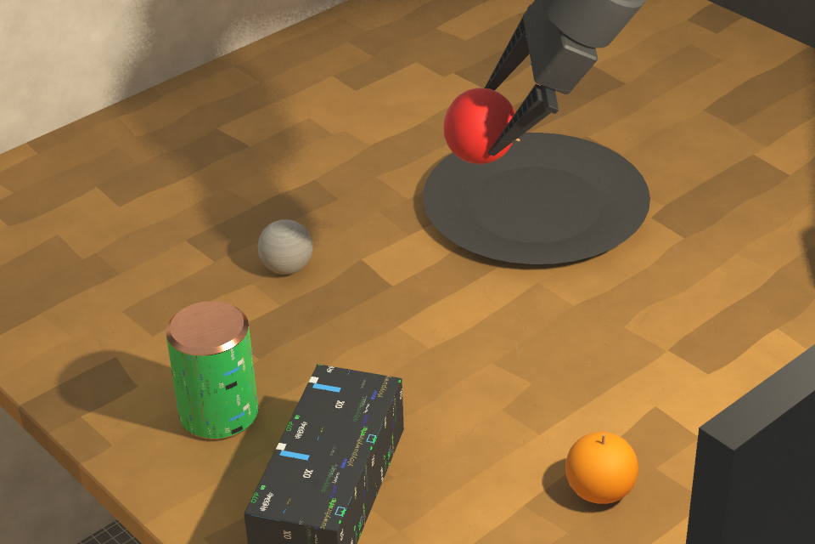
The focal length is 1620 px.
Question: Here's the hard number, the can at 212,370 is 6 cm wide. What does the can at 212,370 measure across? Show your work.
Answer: Physical size ≈ 6.0 cm (from the question)
There's nothing to calculate: the width is 6.0 cm.
